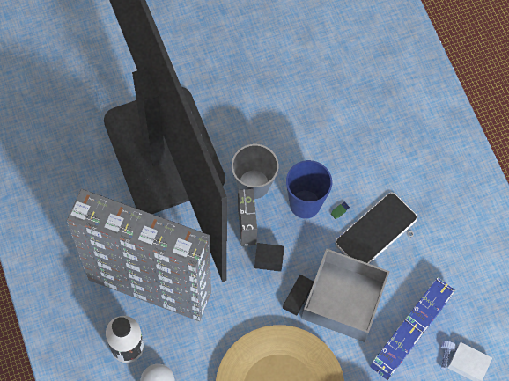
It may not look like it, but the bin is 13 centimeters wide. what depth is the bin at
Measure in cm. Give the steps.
Real size ≈ 13.0 cm (from the question)
Edges: (314, 283), (377, 306)
Size in the image = √((377 − 314)² + (306 − 283)²) = 67 px
Focal length ≈ 1170 px
Distance = focal length × real size / size in the image = 1170 × 13.0 / 67 = 227.0 cm
